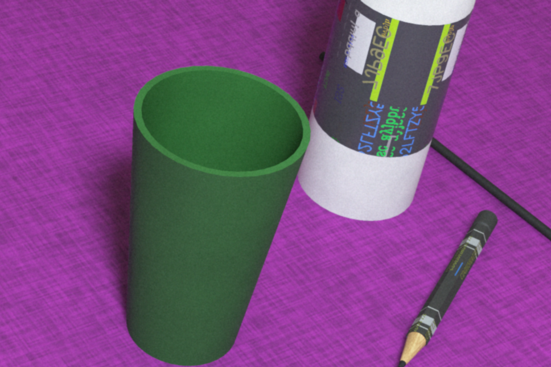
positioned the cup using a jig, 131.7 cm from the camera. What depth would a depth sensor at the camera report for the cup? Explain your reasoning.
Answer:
Depth = 131.7 cm (your figure)
So the depth is 131.7 cm.
